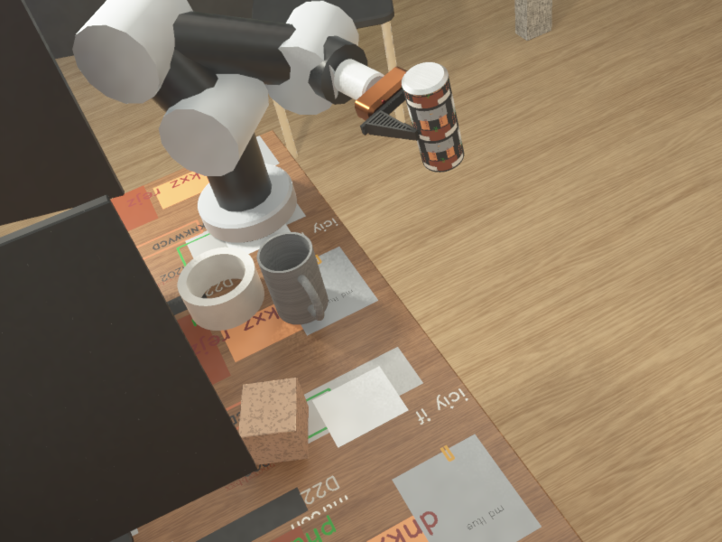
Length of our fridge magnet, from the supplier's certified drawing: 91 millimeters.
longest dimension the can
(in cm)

approx. 13.7 cm

